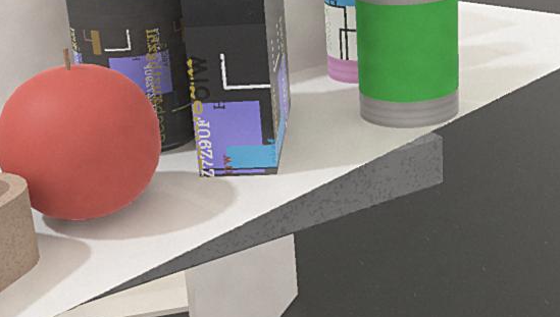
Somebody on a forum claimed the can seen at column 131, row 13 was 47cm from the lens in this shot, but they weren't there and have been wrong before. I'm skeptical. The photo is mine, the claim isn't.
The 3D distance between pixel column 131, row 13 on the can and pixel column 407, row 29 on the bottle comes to 14cm.
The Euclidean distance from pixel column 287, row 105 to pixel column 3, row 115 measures 18cm.
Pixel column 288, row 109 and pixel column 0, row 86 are 16cm apart.
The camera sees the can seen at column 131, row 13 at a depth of 53cm.
